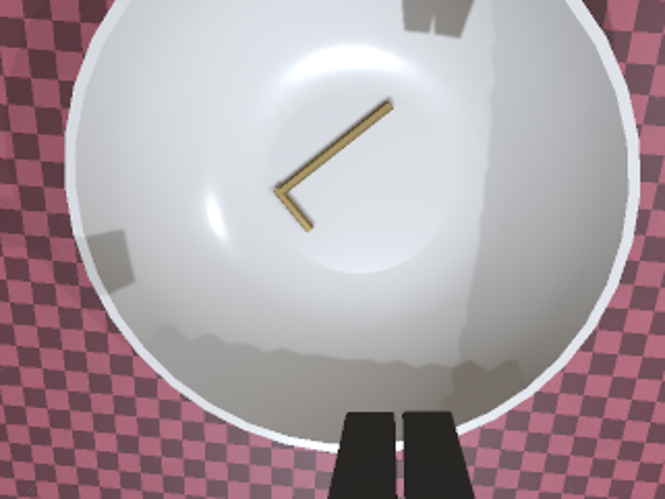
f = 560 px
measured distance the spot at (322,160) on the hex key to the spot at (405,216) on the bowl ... 1.3 in.
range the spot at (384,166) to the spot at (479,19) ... 2.1 in.
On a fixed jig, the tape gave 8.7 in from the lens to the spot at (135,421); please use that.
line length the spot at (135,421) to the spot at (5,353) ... 2.1 in.
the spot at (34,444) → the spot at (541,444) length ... 7.8 in.
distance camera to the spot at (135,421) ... 8.7 in.
